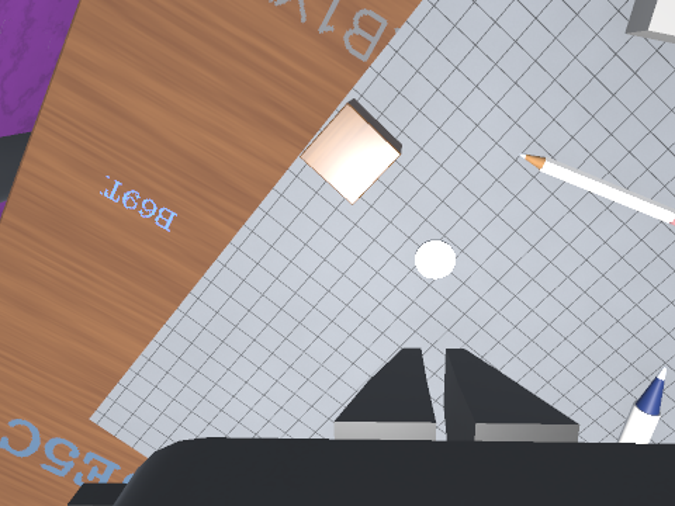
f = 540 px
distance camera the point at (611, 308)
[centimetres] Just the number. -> 27.2
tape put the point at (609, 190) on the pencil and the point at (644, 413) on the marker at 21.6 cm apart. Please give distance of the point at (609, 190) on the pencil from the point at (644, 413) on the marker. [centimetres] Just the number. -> 21.6
